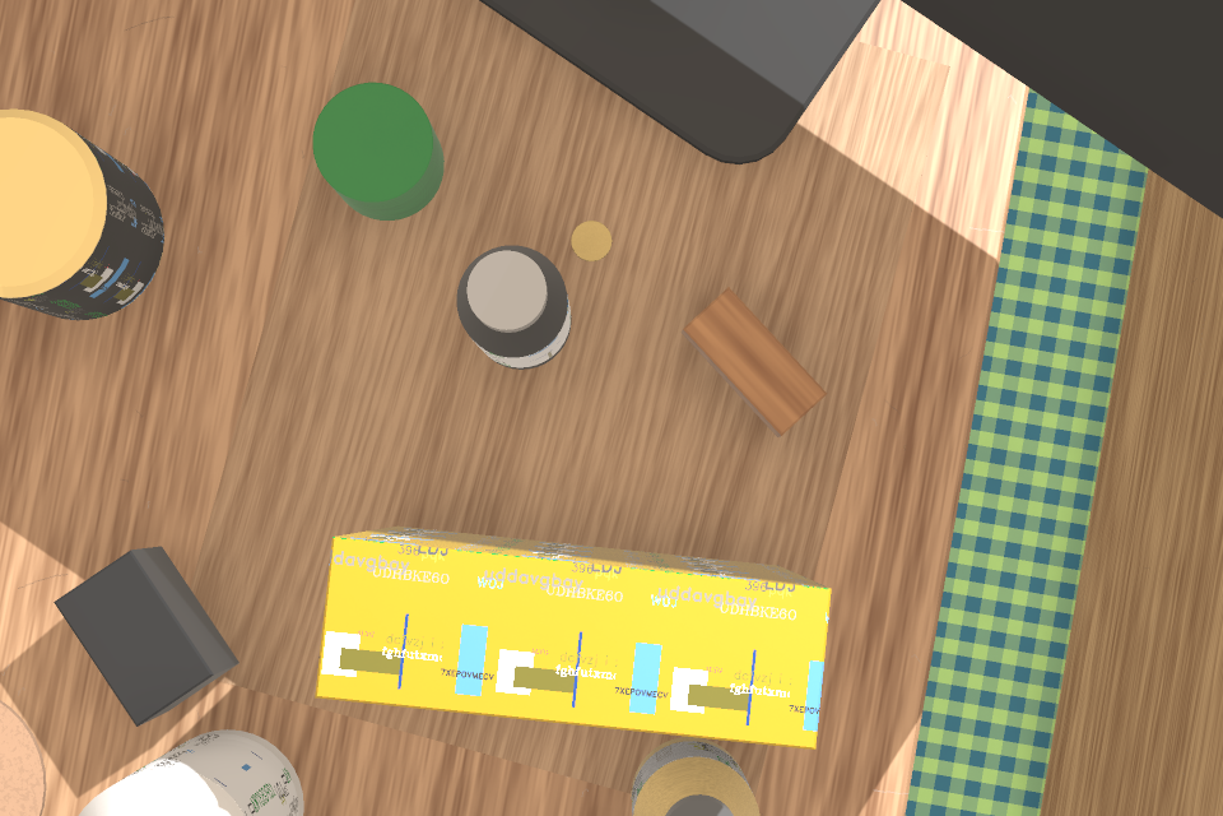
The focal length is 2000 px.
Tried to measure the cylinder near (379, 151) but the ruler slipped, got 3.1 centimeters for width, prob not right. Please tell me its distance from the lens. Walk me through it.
Physical span: about 4.9 cm
Endpoints: (325, 178), (431, 125)
Apparent span = sqrt((431 - 325)^2 + (178 - 125)^2) = 119 px
Distance from the camera = focal length * physical span / apparent span = 2000 * 4.9 / 119 = 82.4 cm
